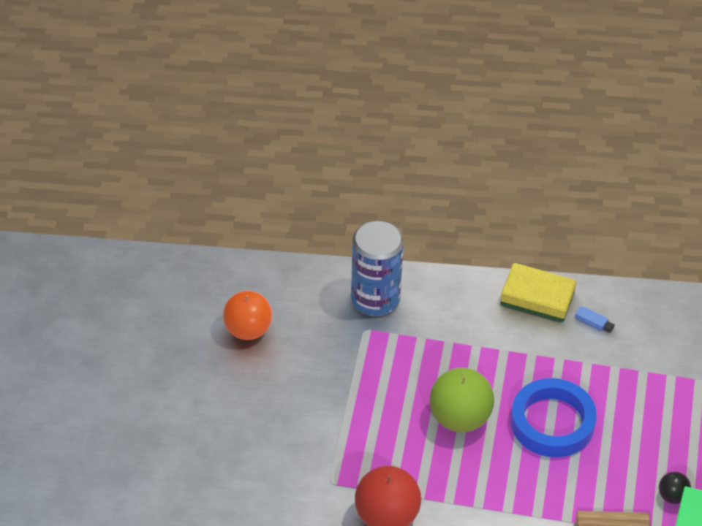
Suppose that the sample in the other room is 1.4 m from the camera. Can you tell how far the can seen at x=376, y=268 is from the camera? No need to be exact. 2.7 m
